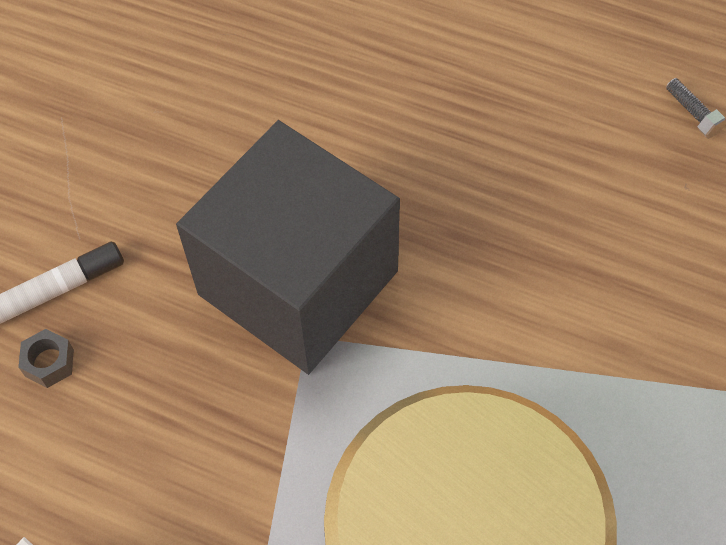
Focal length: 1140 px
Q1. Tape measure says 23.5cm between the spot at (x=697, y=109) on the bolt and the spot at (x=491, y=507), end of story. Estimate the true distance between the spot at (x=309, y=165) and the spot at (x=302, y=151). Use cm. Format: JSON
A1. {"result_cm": 0.7}

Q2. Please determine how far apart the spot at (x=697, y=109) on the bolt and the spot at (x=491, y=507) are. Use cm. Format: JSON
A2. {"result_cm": 23.5}

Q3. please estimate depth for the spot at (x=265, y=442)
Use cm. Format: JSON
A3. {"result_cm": 47.7}

